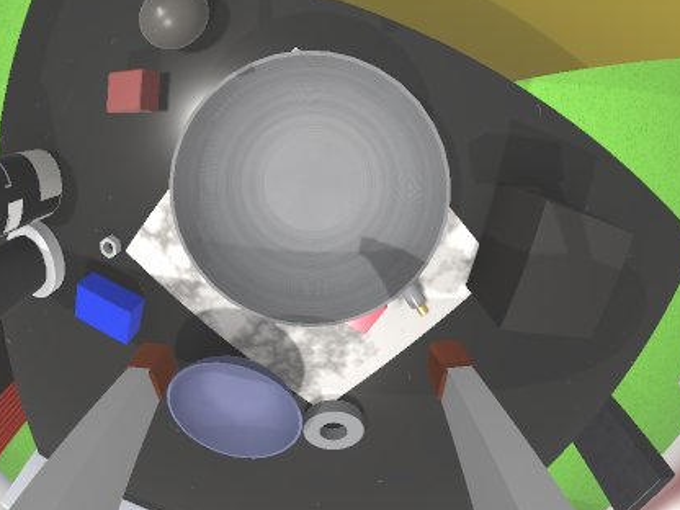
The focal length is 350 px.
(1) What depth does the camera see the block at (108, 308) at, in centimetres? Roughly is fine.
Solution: 29
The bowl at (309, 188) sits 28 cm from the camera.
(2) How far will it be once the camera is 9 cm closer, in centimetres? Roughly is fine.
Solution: 19
